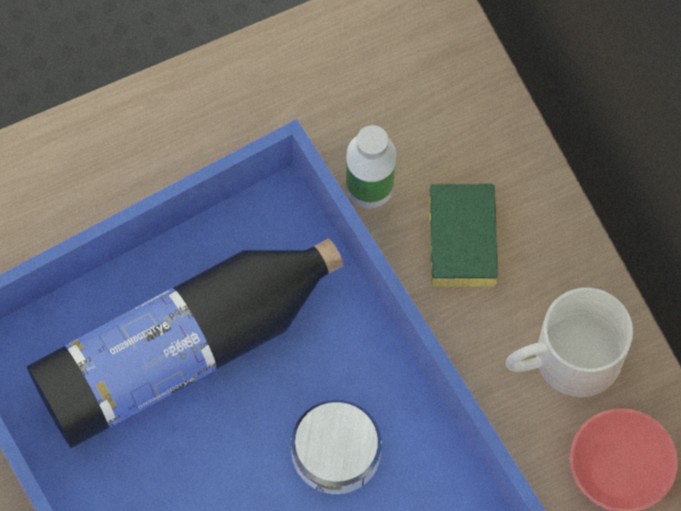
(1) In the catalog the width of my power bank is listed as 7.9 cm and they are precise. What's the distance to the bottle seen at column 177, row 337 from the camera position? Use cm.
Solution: about 211 cm
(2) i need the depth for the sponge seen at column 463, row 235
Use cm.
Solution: about 221 cm
